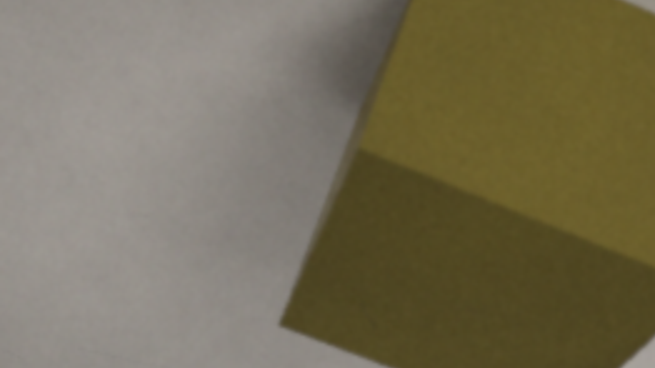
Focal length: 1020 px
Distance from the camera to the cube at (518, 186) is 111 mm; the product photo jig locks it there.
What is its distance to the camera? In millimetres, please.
111 mm
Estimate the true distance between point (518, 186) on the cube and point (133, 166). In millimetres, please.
approx. 103 mm
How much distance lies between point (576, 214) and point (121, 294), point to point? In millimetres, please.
approx. 146 mm
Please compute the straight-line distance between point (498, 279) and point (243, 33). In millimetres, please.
approx. 64 mm
